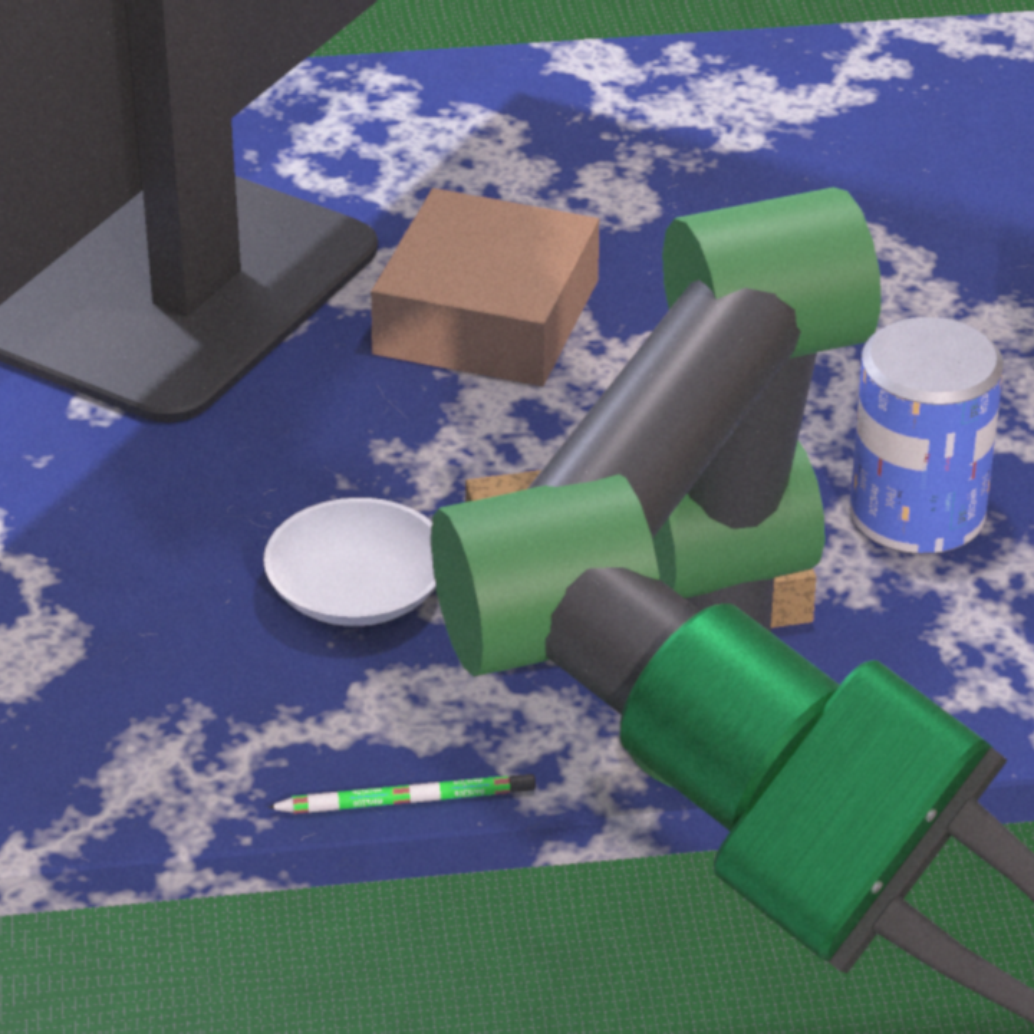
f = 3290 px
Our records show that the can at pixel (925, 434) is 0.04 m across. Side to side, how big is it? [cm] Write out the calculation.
True size = 4.0 cm (your figure)
Answer: 4.0 cm
